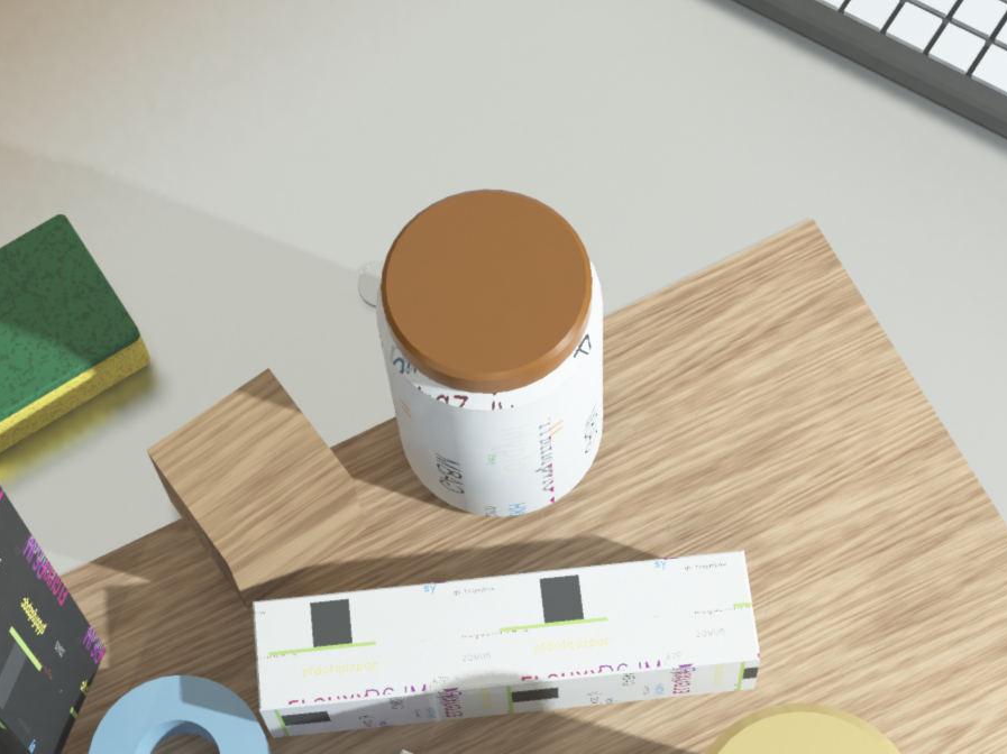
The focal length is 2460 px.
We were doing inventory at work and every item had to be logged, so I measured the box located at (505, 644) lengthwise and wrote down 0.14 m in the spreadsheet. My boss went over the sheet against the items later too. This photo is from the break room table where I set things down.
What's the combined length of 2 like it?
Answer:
0.28 m
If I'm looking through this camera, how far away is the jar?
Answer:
approx. 0.649 m
